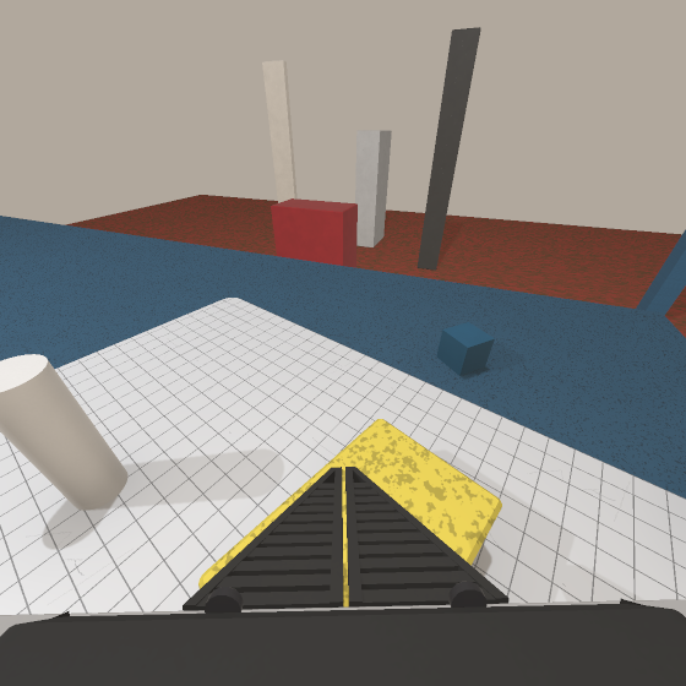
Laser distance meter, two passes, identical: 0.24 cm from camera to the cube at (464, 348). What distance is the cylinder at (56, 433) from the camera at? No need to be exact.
13 cm
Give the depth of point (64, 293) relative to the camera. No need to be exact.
38 cm
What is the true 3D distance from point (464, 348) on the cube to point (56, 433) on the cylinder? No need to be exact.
25 cm
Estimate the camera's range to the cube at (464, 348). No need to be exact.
0.24 cm can't be right. It looks like about 24 cm.
